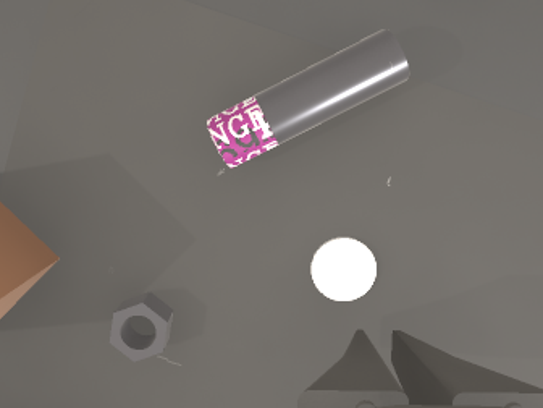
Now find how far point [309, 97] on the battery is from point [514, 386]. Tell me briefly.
It's about 9.4 cm.

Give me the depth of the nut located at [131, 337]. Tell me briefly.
Estimated at 16.4 cm.

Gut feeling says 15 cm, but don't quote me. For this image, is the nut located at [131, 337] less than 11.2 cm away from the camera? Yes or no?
No

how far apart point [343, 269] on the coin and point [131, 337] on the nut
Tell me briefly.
It comes to 8.1 cm.

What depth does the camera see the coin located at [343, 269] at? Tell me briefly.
About 16.3 cm.

